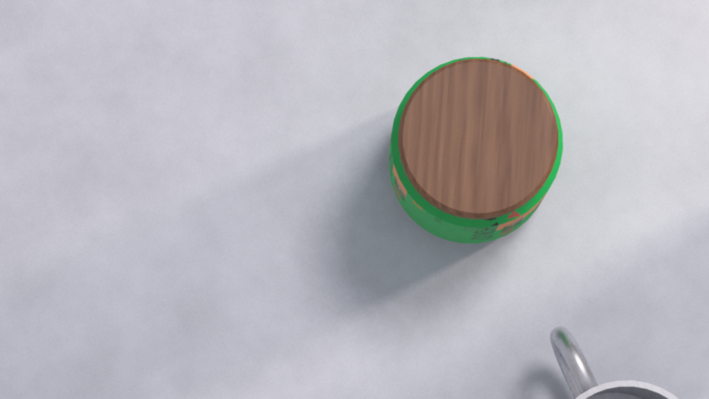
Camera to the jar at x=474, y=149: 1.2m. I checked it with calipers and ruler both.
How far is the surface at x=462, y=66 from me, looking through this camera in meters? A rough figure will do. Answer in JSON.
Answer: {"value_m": 1.2}
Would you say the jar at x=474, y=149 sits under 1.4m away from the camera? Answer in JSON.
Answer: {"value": true}
